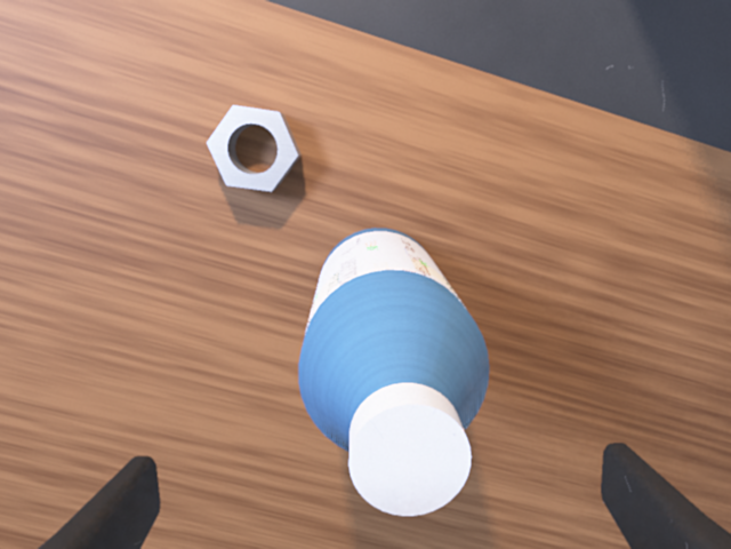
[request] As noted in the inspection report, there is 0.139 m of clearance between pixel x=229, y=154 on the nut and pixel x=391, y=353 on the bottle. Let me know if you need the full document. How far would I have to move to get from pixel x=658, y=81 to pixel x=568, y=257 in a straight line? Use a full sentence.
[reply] The vector from pixel x=658, y=81 to pixel x=568, y=257 has a length of 0.087 m.
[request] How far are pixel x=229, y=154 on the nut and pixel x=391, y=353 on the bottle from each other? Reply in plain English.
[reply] Straight-line distance, pixel x=229, y=154 on the nut to pixel x=391, y=353 on the bottle: 0.139 m.
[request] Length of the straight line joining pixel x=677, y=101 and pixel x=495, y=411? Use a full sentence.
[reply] The 3D distance between pixel x=677, y=101 and pixel x=495, y=411 comes to 0.165 m.
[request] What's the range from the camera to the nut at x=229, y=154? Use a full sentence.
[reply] The depth of the nut at x=229, y=154 is 0.246 m.
